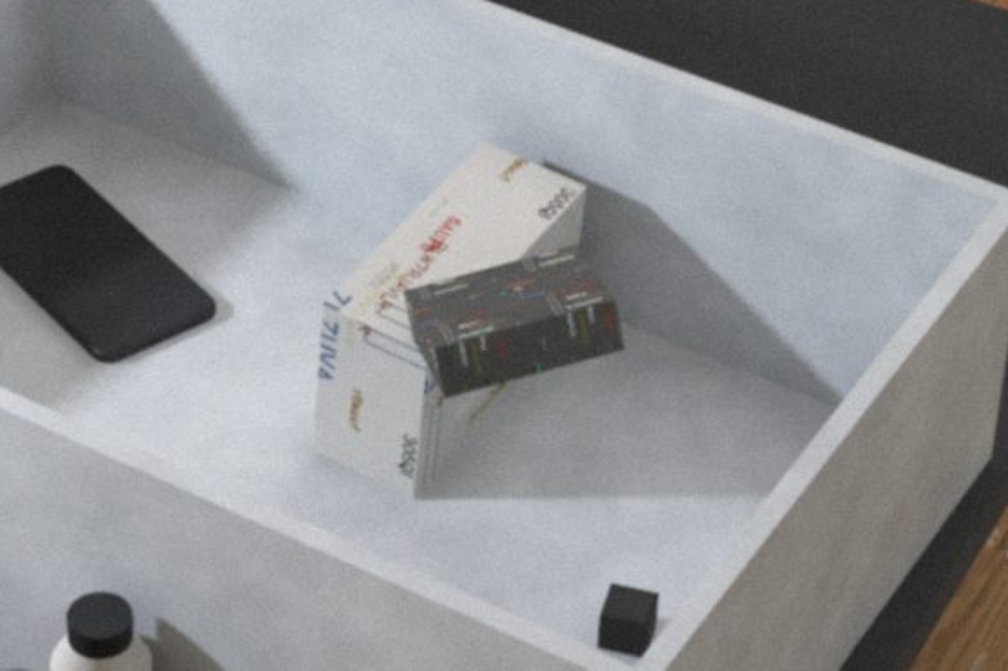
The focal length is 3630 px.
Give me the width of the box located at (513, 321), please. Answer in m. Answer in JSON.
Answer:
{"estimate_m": 0.09}
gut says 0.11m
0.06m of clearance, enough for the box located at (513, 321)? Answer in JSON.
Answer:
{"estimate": false}
